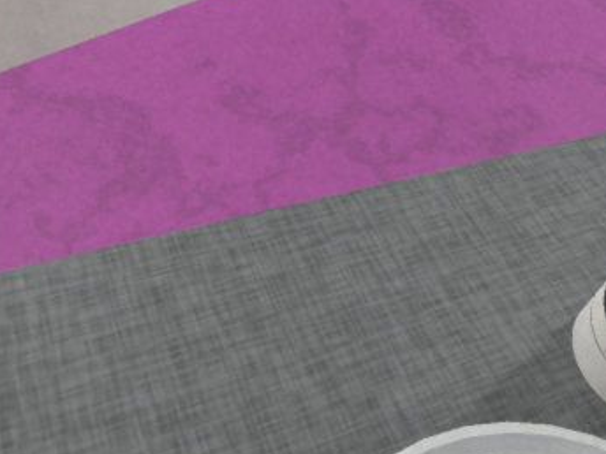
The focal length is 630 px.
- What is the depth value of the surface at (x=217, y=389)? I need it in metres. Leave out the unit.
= 0.203
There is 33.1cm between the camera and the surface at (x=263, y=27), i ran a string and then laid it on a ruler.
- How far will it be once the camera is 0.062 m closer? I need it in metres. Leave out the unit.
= 0.269
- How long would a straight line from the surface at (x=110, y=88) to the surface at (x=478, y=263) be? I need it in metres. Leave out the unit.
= 0.177
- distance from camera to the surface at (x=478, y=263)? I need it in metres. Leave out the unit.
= 0.247
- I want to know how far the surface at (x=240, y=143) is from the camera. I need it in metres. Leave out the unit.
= 0.276
